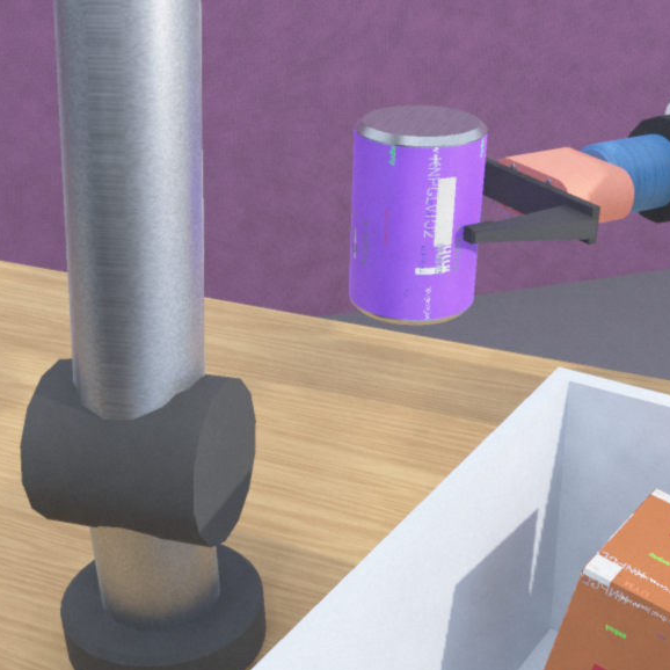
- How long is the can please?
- around 12.5 cm
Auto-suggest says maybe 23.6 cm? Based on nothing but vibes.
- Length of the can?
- around 12.5 cm
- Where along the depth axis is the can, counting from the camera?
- around 69.8 cm
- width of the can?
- around 7.2 cm
